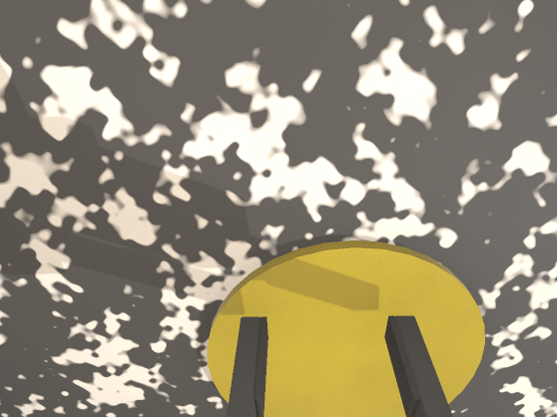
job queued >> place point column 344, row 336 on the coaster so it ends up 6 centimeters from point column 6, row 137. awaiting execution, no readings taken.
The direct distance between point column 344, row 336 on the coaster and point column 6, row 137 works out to 11 centimeters.
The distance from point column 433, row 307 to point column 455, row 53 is 8 centimeters.
